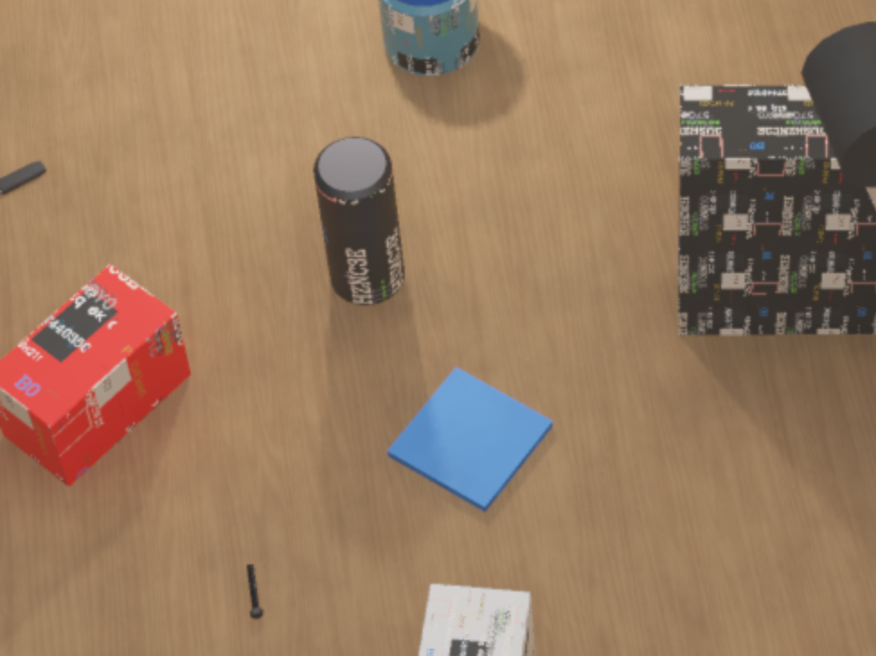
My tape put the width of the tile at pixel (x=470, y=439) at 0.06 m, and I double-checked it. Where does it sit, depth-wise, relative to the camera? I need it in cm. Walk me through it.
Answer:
Physical span ≈ 6.0 cm (as stated)
Edge pixels: (421, 410), (519, 467)
Span in pixels = √((519 - 421)² + (467 - 410)²) = 113 px
Focal length ≈ 2940 px
Depth = focal length × physical span / span in pixels = 2940 × 6.0 / 113 = 156.1 cm
